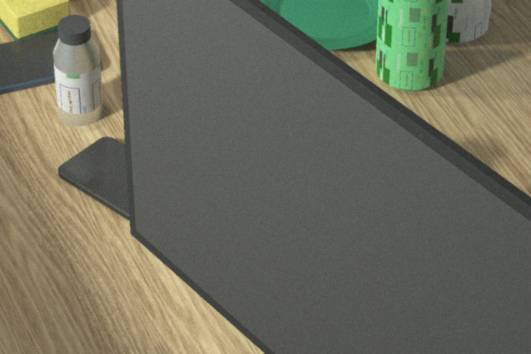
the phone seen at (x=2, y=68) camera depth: 1.9m
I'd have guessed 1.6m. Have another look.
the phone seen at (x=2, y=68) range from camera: 1.9m
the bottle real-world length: 0.1m
